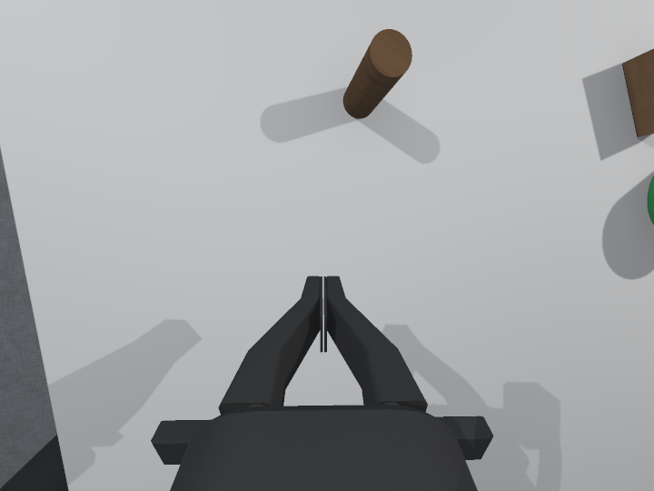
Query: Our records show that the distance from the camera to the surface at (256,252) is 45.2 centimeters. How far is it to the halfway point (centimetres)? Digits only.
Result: 22.6
